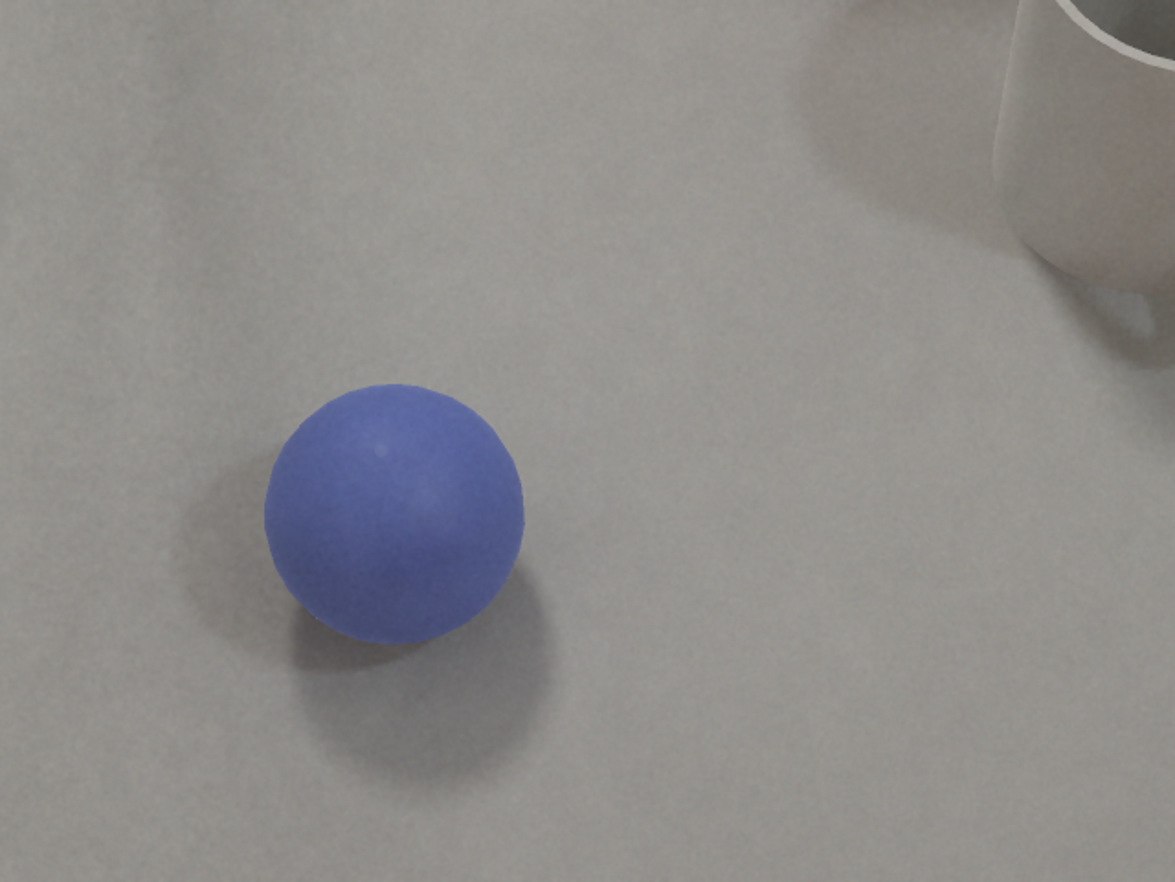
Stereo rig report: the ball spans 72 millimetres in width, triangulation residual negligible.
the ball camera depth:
691 millimetres
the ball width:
72 millimetres
